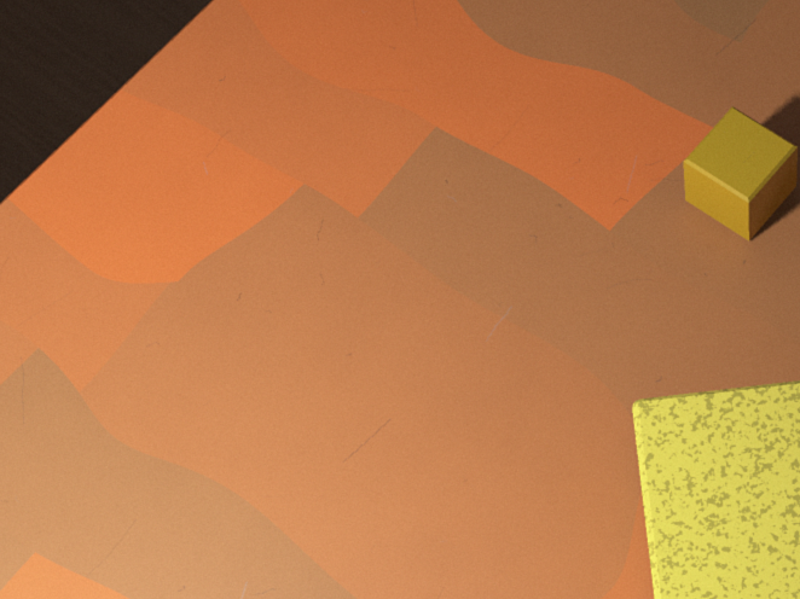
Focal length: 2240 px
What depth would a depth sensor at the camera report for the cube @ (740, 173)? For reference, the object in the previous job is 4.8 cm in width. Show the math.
Actual size ≈ 3.6 cm
Edge pixels: (698, 145), (782, 199)
Size in pixels = √((782 - 698)² + (199 - 145)²) = 100 px
Distance = focal length × actual size / size in pixels = 2240 × 3.6 / 100 = 80.6 cm
